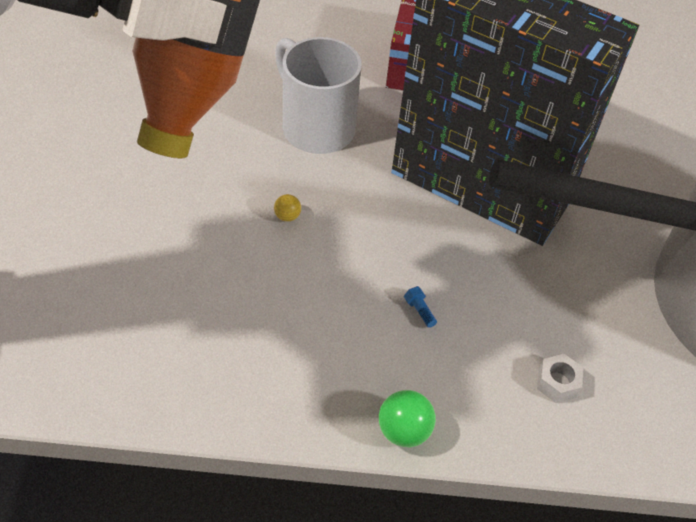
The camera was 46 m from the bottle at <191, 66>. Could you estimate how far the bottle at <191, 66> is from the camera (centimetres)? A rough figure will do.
It looks closer to 46 centimetres, so I'd double-check that 46 m.
